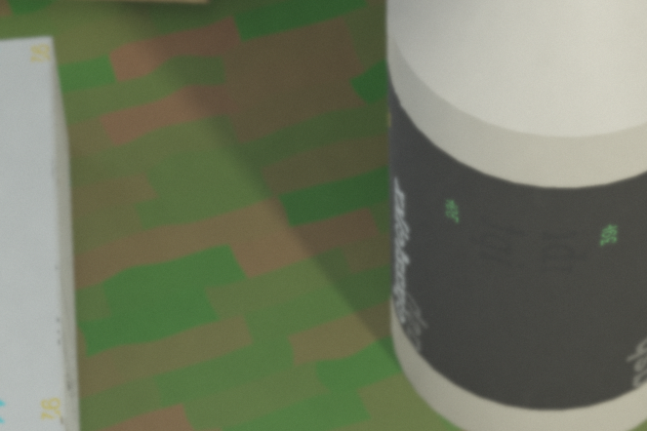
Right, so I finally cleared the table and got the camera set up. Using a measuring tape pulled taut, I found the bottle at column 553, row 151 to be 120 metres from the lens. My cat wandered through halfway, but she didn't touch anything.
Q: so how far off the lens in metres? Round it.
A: That 120 metres doesn't fit this picture. I'd estimate 0.53 metres.
